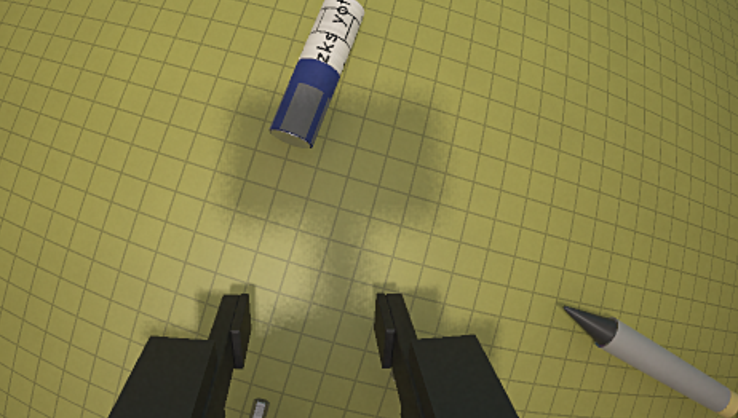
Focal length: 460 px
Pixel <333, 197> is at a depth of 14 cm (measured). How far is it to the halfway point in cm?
7 cm

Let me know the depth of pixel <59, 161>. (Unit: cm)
12.8 cm

